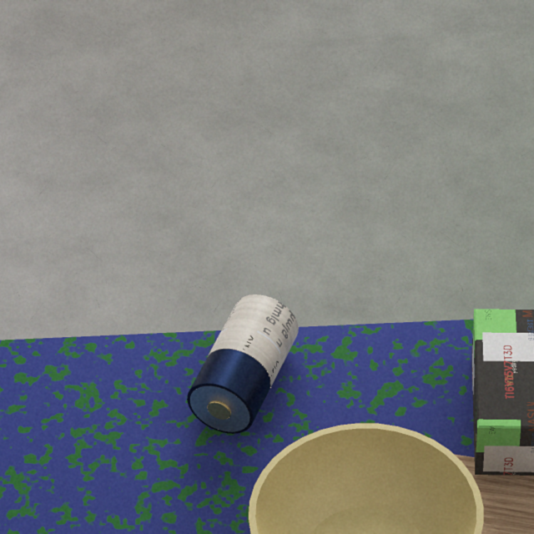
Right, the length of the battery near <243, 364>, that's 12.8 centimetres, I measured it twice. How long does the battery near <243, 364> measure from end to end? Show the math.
Physical size = 12.8 cm (your figure)
Answer: 12.8 cm
